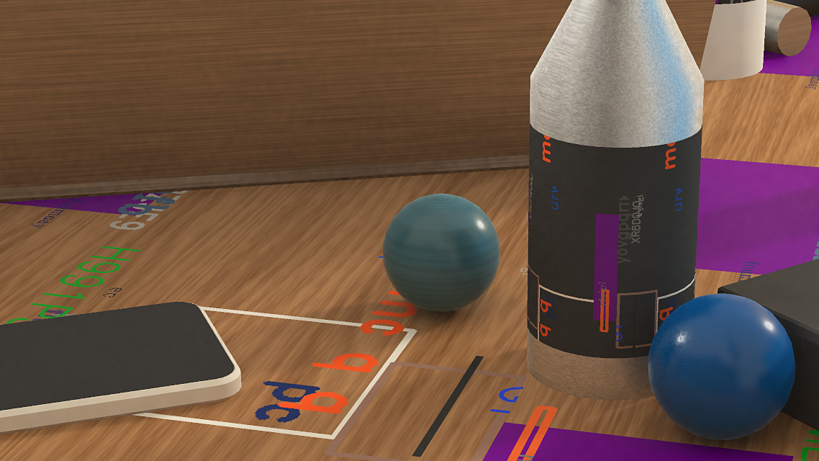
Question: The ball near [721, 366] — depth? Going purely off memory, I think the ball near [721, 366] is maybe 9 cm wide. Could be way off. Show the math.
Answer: True span ≈ 4.4 cm
Edges: (670, 314), (773, 418)
Span in pixels = √((773 − 670)² + (418 − 314)²) = 146 px
Focal length ≈ 1910 px
Distance = focal length × true span / span in pixels = 1910 × 4.4 / 146 = 57.6 cm
